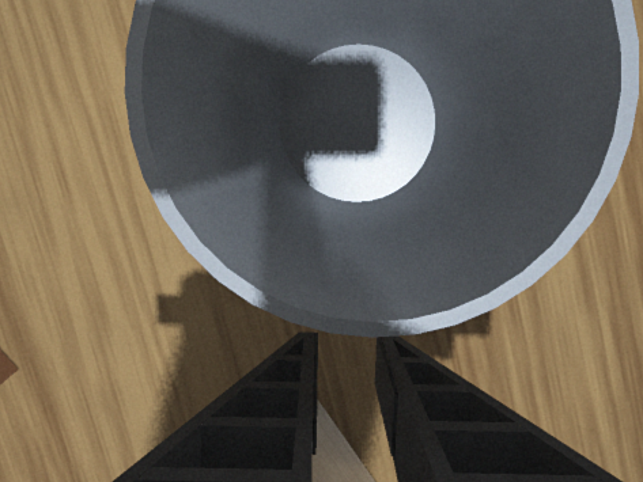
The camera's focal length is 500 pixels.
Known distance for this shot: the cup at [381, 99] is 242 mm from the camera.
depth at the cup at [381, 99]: 242 mm
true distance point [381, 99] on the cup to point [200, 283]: 132 mm
